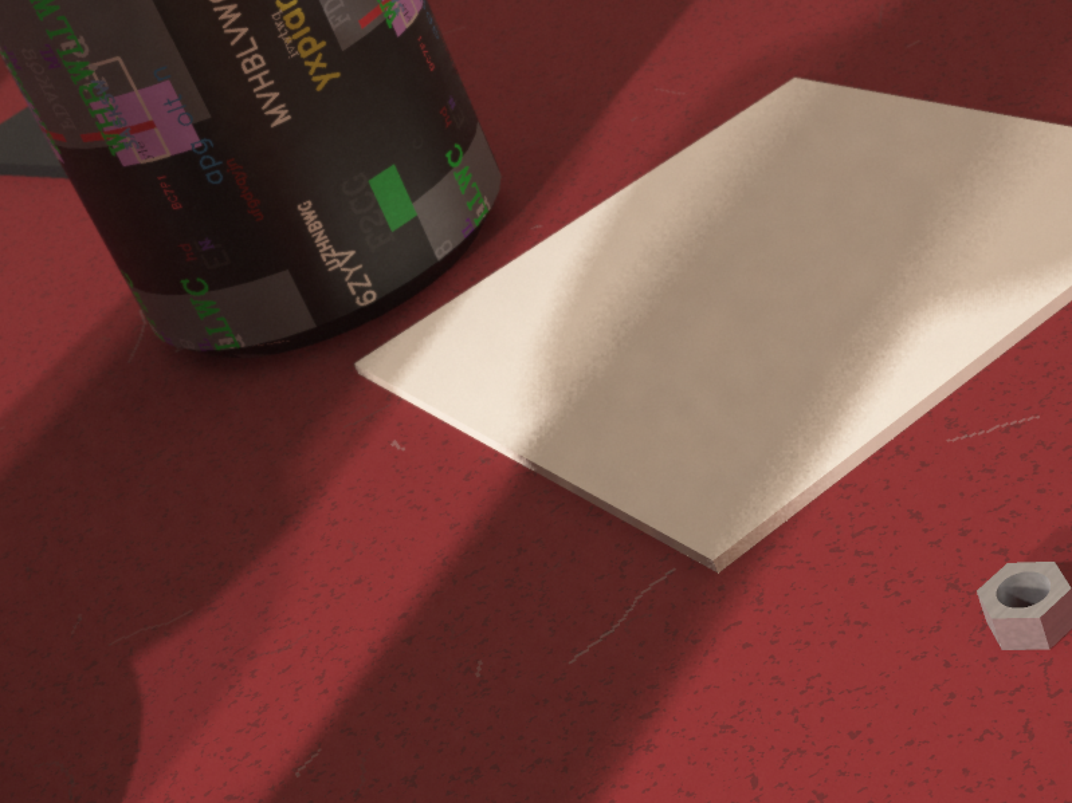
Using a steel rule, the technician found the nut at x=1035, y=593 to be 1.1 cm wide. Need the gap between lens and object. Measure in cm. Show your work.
Actual size = 1.1 cm (your figure)
Opposite edges: (986, 620), (1071, 591)
Size in pixels = √((1071 − 986)² + (620 − 591)²) = 90 px
Focal length ≈ 1830 px
Depth = focal length × actual size ÷ size in pixels = 1830 × 1.1 ÷ 90 = 22.4 cm
